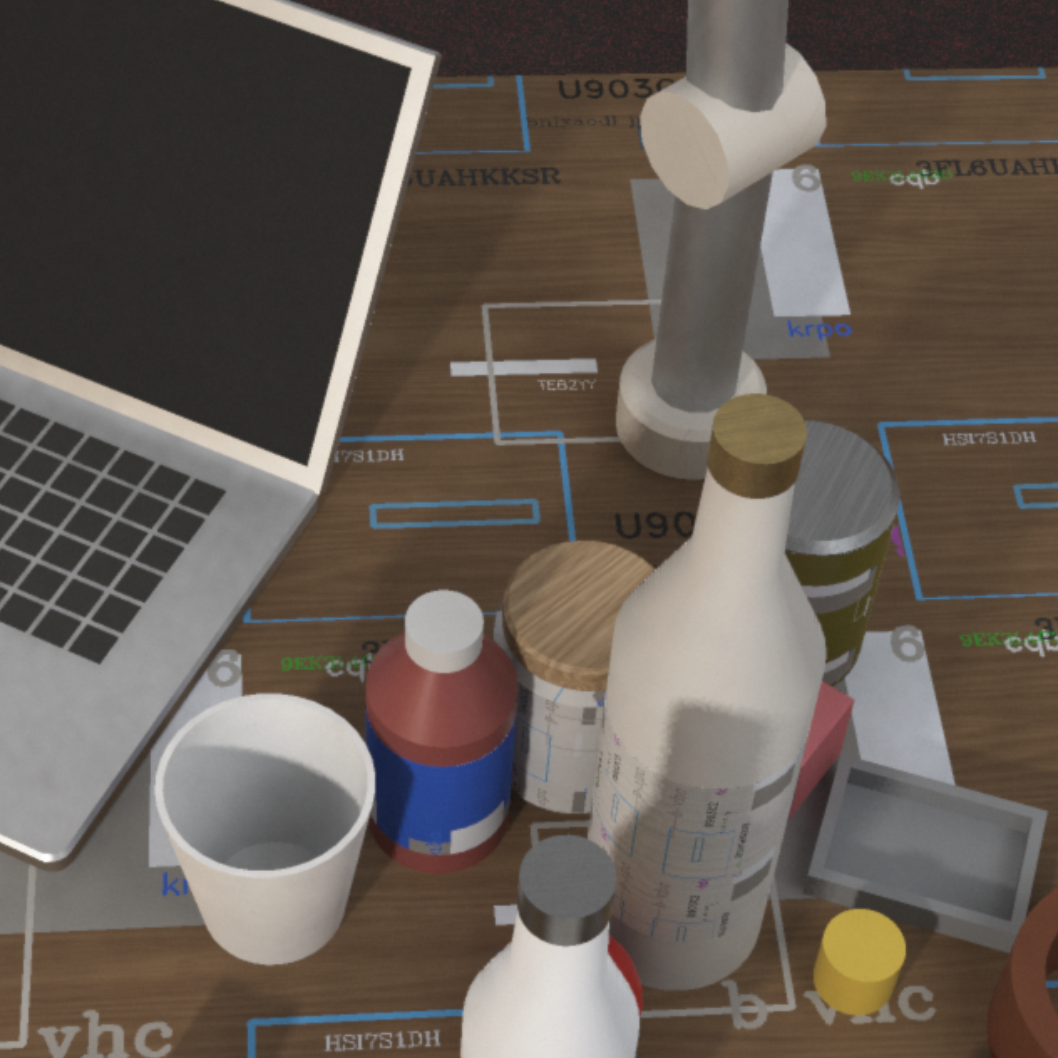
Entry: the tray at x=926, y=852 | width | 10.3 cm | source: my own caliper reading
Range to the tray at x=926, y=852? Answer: 117.4 cm.
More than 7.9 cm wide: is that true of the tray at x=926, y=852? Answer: yes
